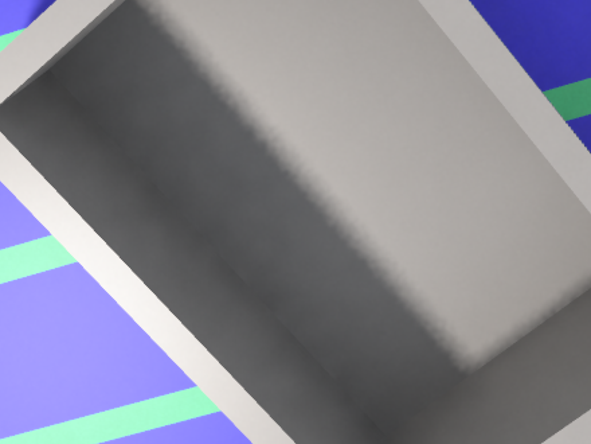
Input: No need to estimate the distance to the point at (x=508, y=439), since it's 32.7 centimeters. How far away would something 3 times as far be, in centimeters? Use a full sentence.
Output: That comes to 98.1 centimeters.
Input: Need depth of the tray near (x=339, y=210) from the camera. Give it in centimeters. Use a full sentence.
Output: The z-distance from the camera to the tray near (x=339, y=210) is 36.1 centimeters.
